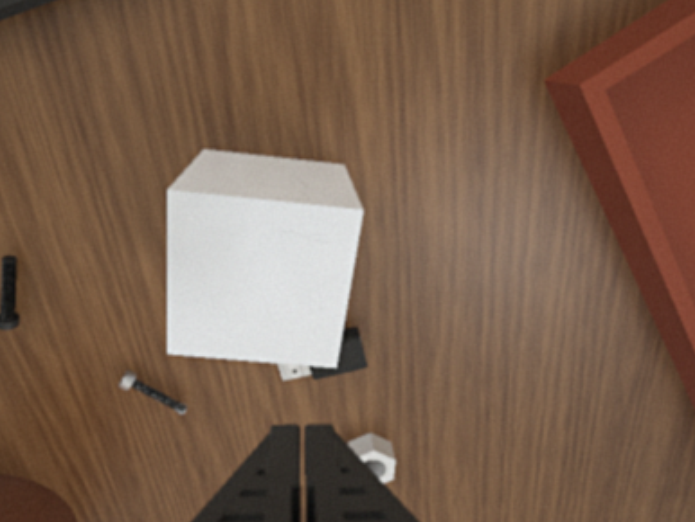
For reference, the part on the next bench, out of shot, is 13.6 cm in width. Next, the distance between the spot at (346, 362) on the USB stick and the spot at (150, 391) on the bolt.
About 8.1 cm
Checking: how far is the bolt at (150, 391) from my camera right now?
About 18.4 cm
